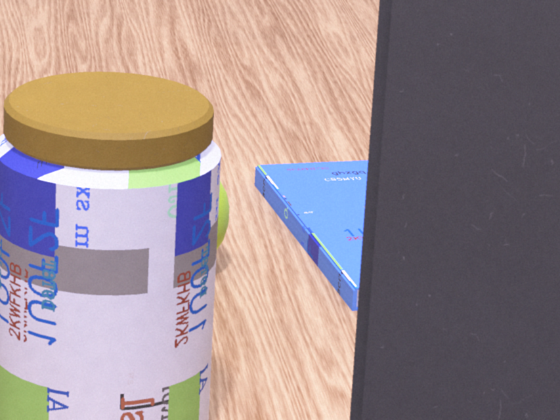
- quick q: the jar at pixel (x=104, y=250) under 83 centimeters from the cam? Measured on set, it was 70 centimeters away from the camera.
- yep
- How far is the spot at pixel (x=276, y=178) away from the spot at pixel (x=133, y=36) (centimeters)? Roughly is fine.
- ~25 centimeters
